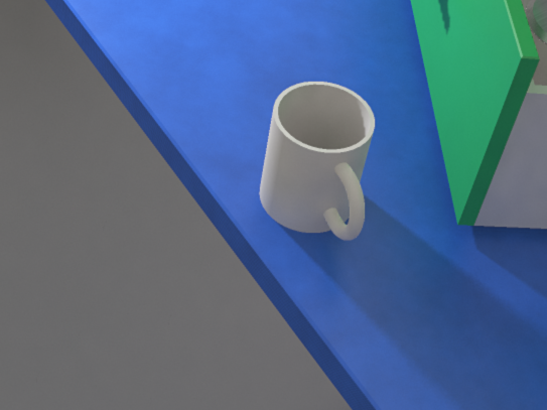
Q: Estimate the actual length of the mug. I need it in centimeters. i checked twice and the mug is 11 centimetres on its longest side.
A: 11 centimetres
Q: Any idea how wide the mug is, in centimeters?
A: ~7.1 centimetres
